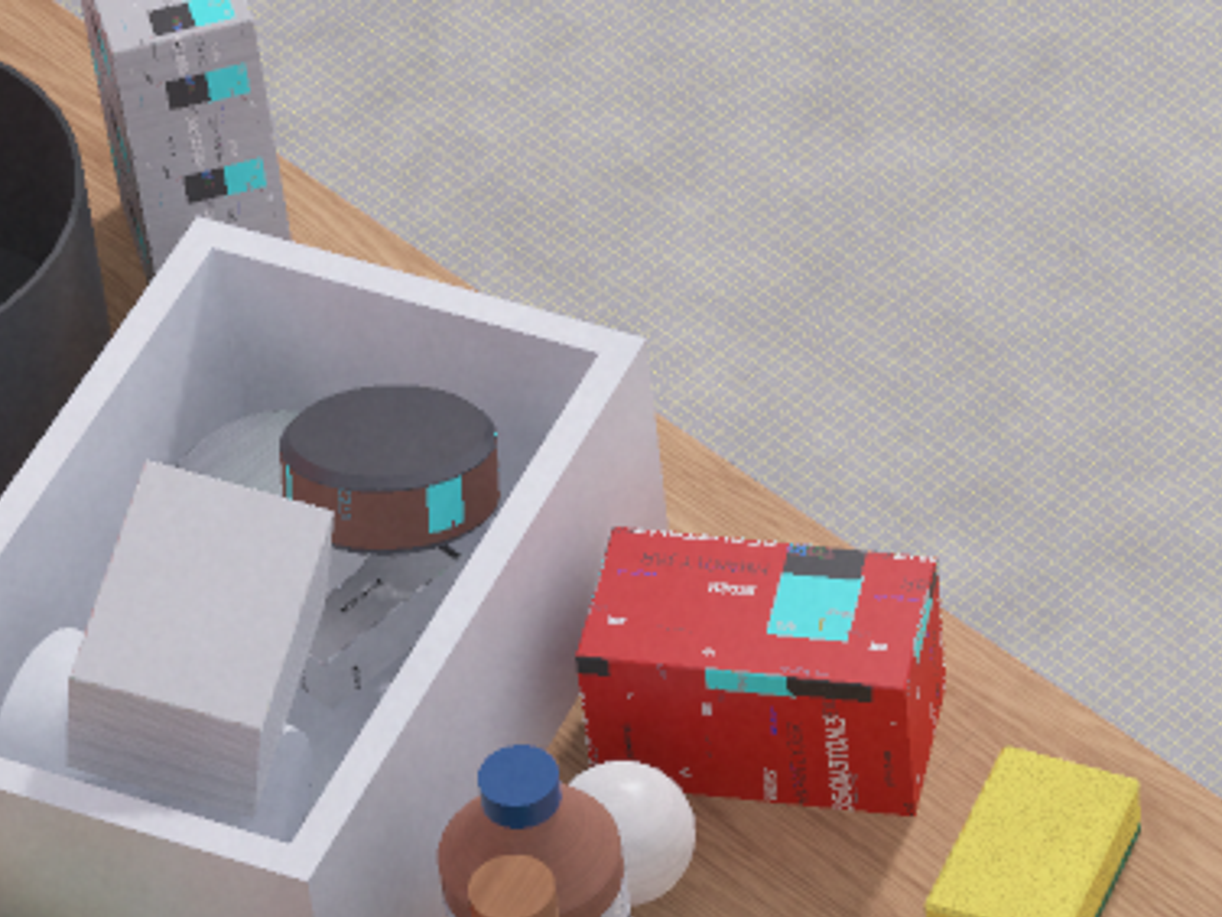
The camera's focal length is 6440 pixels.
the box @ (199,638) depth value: 241 centimetres
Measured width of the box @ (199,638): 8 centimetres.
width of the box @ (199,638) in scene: 8 centimetres
